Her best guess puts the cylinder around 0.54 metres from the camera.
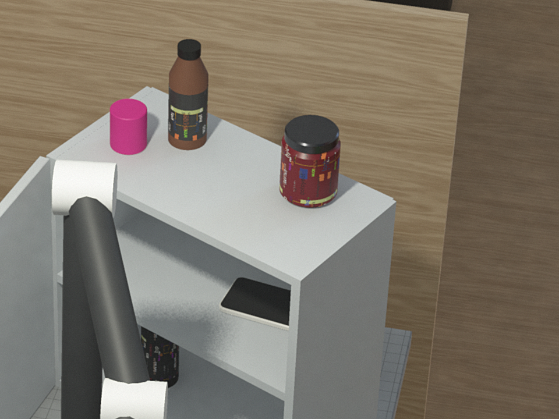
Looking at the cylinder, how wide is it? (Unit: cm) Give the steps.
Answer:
Distance ≈ 295.4 cm
Edges: (110, 126), (147, 126)
Apparent span = 147 − 110 = 37 px
Focal length ≈ 2310 px
Real span = distance × apparent span ÷ focal length = 295.4 × 37 ÷ 2310 = 4.7 cm
